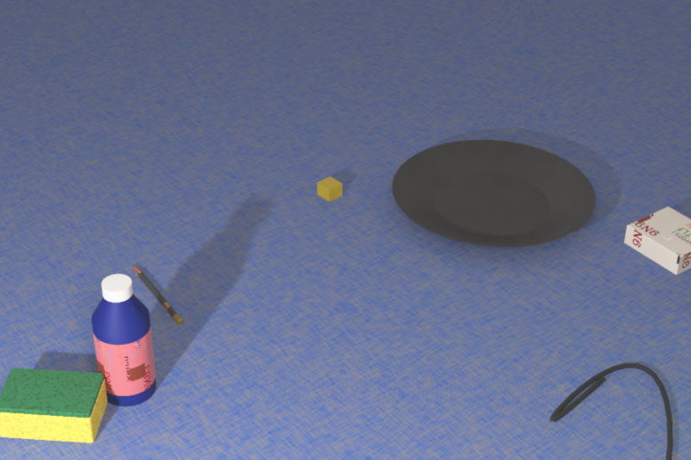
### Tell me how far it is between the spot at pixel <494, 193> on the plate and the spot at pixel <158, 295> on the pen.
From the spot at pixel <494, 193> on the plate to the spot at pixel <158, 295> on the pen it is 0.48 metres.

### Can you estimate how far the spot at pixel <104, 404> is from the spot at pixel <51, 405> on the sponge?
The Euclidean distance from the spot at pixel <51, 405> on the sponge to the spot at pixel <104, 404> measures 0.06 metres.

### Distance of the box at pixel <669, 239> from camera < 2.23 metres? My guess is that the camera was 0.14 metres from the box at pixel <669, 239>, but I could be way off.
Yes

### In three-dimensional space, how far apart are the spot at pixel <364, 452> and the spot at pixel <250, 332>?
In the real scene, the spot at pixel <364, 452> and the spot at pixel <250, 332> are separated by 0.23 metres, point to point.

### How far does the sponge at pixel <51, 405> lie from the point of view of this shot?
The sponge at pixel <51, 405> has a depth from the camera of 1.22 metres.

